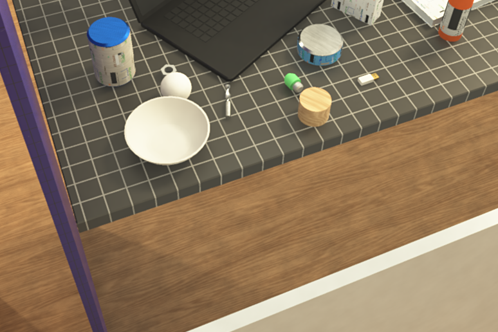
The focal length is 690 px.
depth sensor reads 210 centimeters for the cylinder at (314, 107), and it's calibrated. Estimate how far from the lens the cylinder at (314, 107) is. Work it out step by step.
Depth ~ 210.0 cm (given)
So the depth is 210.0 cm.
